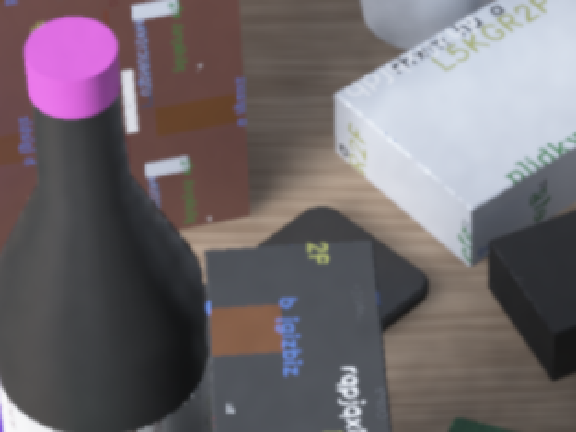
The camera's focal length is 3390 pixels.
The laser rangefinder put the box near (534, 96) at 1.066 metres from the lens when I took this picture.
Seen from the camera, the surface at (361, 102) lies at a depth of 1.066 metres.
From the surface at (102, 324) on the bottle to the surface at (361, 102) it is 0.242 metres.
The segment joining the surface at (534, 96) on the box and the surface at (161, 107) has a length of 0.123 metres.
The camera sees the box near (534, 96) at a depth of 1.066 metres.
